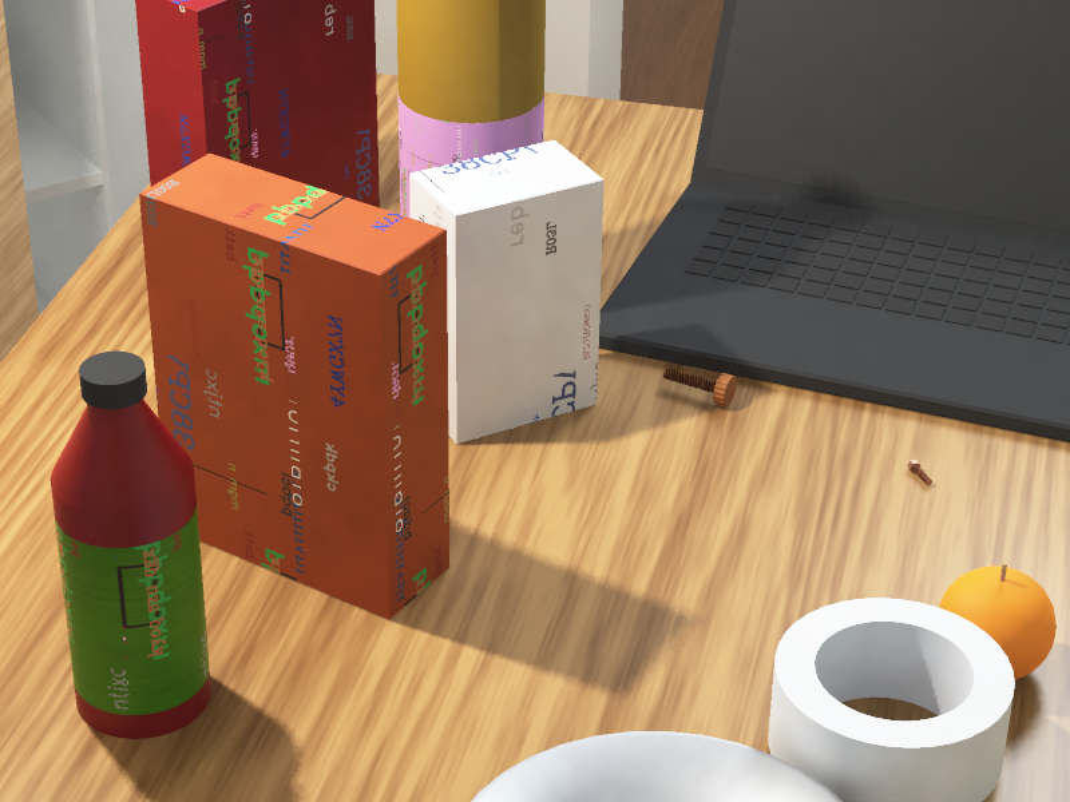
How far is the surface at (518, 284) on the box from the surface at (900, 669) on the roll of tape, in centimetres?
Approx. 32.3 cm
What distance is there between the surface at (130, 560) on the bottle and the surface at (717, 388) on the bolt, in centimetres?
Approx. 43.7 cm
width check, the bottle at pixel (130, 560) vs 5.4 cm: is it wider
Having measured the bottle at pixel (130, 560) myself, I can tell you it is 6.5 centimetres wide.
Yes
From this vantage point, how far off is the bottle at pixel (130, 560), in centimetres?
Approx. 110.5 cm
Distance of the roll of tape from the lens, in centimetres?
Approx. 118.4 cm
